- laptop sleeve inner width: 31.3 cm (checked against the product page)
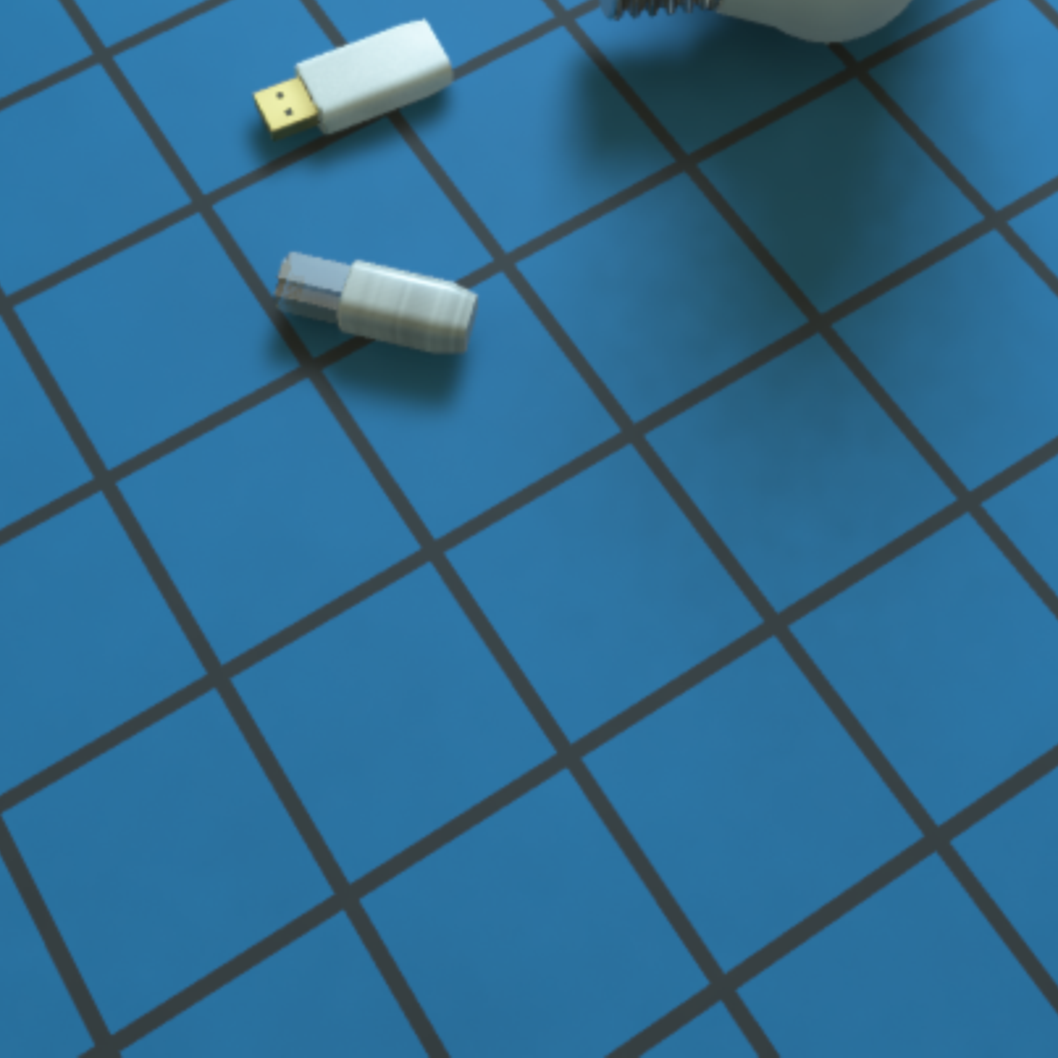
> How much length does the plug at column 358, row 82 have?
approx. 4.6 cm
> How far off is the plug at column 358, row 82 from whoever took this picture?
approx. 37 cm
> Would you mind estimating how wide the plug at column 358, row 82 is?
approx. 1.9 cm
